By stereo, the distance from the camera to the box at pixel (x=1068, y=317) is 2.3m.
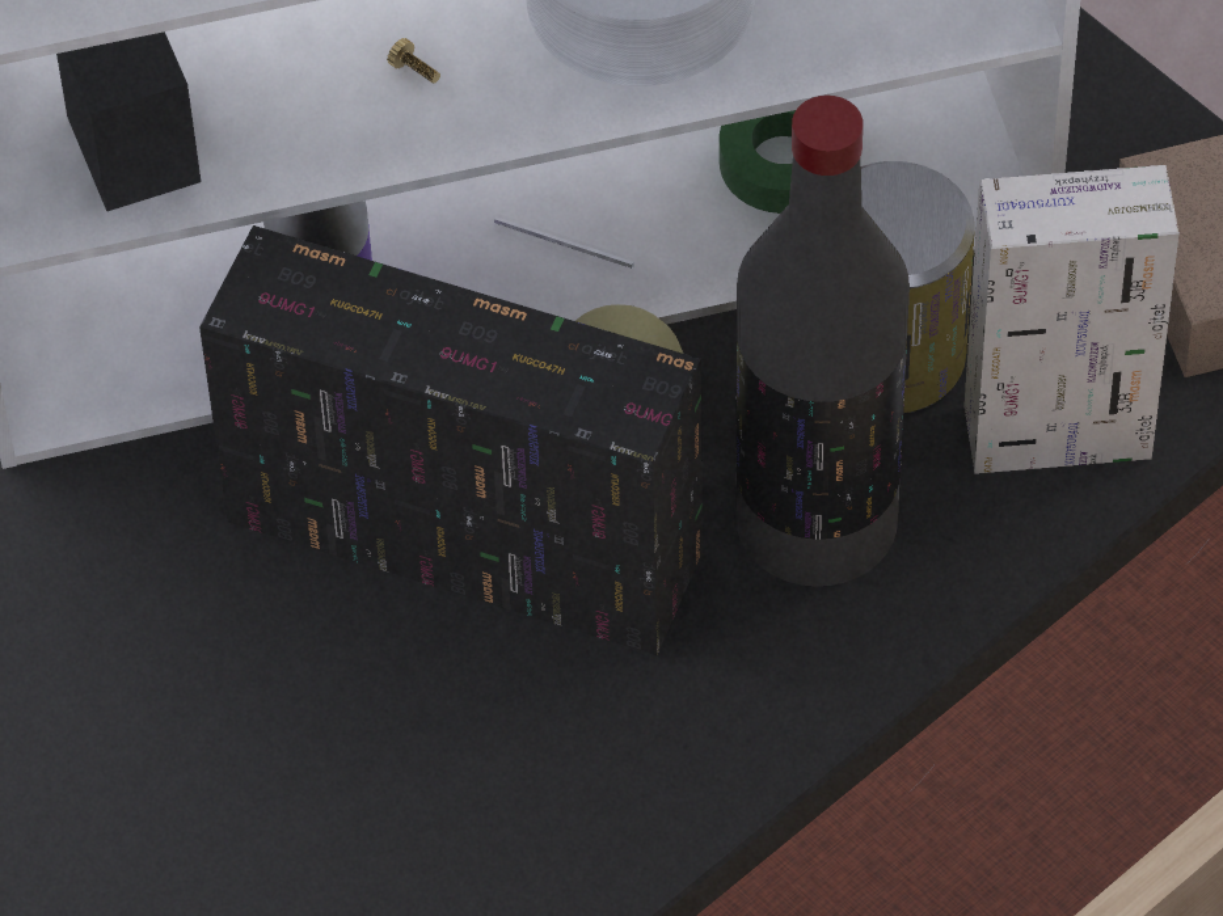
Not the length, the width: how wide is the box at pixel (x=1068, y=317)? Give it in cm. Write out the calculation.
Depth = 230.0 cm, as given
Opposite edges: (970, 312), (1166, 325)
Size in pixels = sqrt((1166 - 970)^2 + (325 - 312)^2) = 196 px
Focal length: about 5050 px
Physical size = depth * size in pixels / focal length = 230.0 * 196 / 5050 = 8.9 cm
